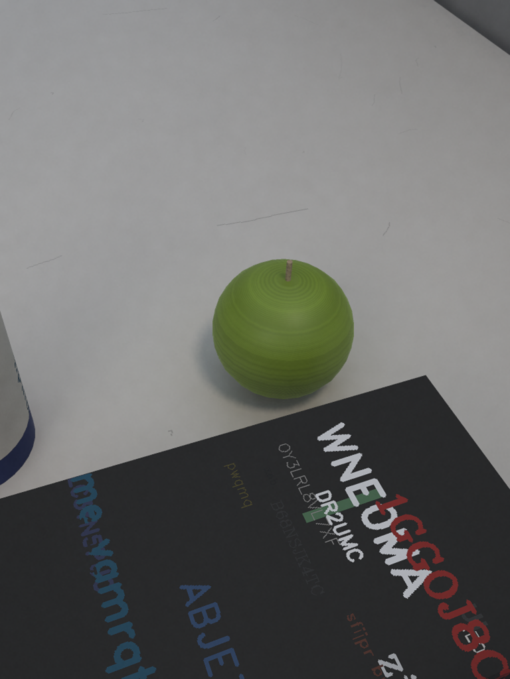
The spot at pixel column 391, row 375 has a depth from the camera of 13.8 inches.
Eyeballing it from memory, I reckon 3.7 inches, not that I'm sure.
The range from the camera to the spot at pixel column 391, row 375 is 13.8 inches.
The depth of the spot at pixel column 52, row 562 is 8.1 inches.
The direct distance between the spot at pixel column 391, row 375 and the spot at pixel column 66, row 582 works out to 7.8 inches.
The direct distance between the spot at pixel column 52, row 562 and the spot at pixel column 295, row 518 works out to 2.9 inches.
